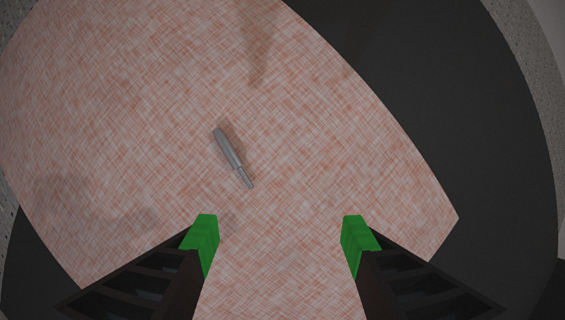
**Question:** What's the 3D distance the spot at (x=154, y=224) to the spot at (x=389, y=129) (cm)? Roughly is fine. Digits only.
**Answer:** 21

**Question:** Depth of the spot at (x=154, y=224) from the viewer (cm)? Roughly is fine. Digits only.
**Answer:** 16

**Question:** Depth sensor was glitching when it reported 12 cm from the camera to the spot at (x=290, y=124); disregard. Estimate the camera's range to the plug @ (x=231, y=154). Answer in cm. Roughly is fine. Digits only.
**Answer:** 16

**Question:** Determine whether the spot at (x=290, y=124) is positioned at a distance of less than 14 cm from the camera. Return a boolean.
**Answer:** False

